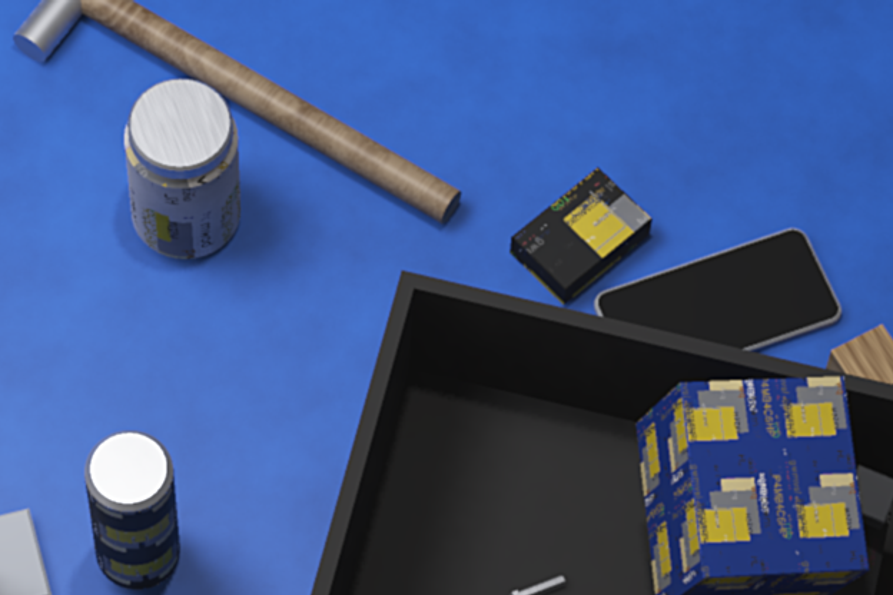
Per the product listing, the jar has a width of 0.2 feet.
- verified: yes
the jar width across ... 0.2 feet.
